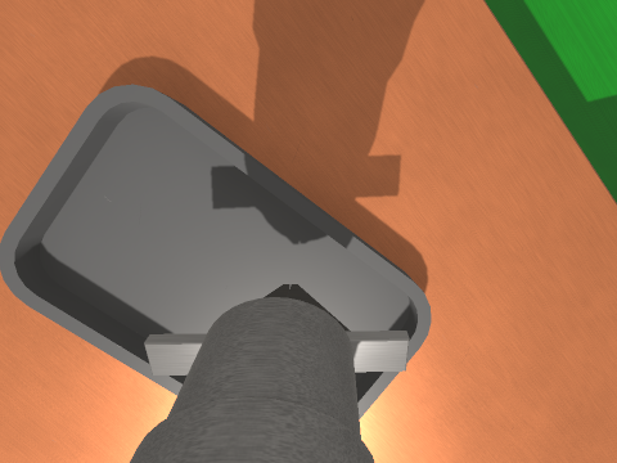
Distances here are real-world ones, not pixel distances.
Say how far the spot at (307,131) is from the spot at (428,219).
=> 88 millimetres
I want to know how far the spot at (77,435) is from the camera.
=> 234 millimetres
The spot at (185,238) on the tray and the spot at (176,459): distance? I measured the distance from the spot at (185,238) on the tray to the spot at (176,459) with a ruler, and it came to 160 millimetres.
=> 160 millimetres
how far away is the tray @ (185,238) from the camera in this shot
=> 225 millimetres
